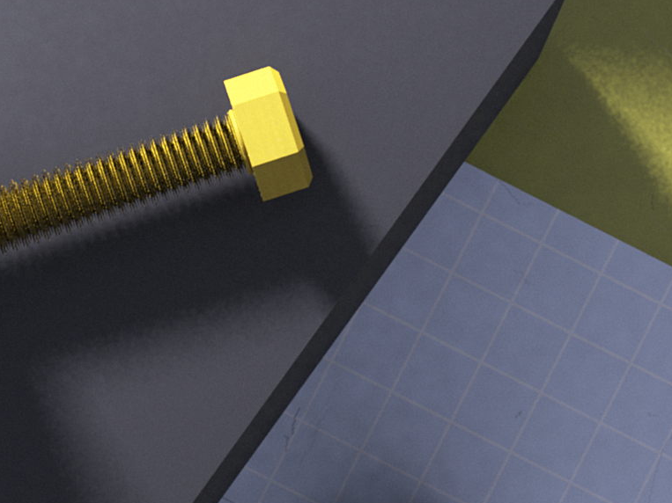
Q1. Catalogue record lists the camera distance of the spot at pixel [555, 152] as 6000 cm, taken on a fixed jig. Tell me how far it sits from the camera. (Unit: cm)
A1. 6000 cm can't be right. It looks like about 140.7 cm.

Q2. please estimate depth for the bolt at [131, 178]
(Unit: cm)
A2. 114.5 cm.

